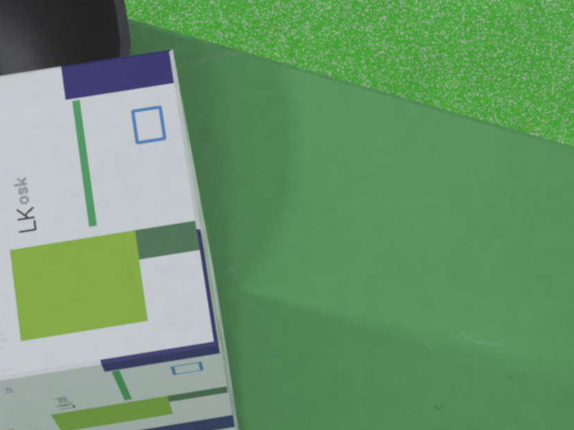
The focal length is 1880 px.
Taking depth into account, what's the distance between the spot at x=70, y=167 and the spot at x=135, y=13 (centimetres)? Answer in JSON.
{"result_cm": 110.2}

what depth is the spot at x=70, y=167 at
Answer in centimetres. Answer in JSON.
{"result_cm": 39.4}

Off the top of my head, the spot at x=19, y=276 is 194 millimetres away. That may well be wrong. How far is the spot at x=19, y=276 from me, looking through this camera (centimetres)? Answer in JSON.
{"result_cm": 38.7}

